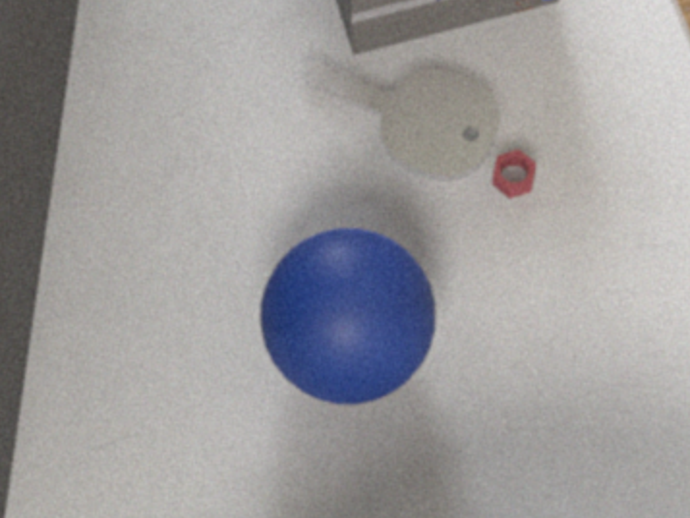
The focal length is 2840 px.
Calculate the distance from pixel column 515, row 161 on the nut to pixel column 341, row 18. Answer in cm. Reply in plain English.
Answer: Close to 5.8 centimetres.
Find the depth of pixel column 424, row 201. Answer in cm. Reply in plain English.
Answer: 67.3 centimetres from the camera.
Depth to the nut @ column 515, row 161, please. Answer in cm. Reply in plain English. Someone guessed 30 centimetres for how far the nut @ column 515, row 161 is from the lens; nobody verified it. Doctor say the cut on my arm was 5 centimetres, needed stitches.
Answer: Depth: 67.4 centimetres.
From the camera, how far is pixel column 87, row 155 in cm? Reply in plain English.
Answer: Close to 67.9 centimetres.
